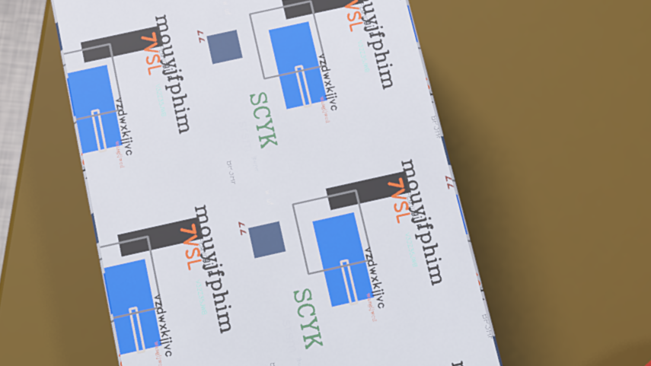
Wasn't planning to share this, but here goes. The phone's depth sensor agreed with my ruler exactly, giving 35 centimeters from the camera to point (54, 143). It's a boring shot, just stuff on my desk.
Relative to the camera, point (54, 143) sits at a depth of 35 centimeters.
